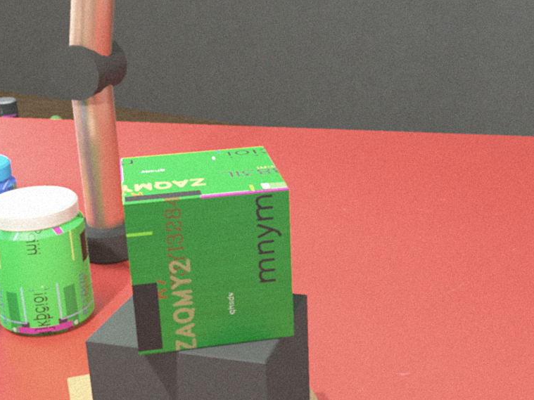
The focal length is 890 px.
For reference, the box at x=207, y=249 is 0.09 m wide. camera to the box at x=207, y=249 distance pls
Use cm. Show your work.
Real size ≈ 9.0 cm (from the question)
Edges: (129, 257), (290, 240)
Size in pixels = sqrt((290 - 129)^2 + (257 - 240)^2) = 162 px
Depth = focal length * real size / size in pixels = 890 * 9.0 / 162 = 49.4 cm
